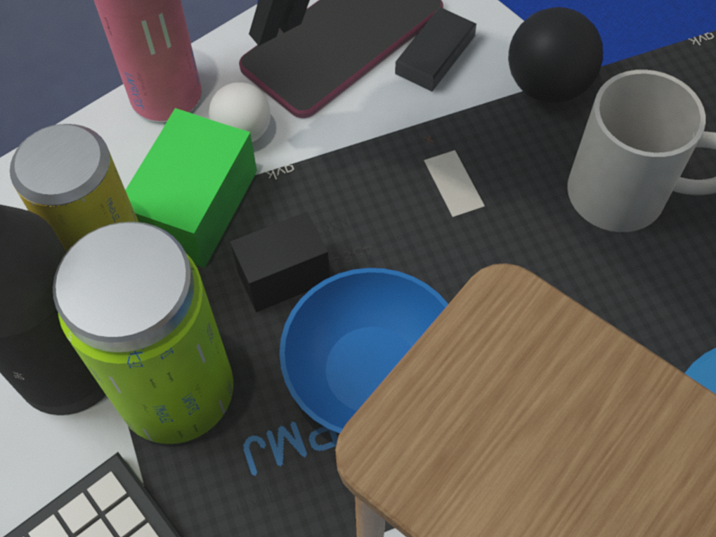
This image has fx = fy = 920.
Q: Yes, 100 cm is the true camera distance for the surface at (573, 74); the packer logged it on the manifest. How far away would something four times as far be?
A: 400 cm
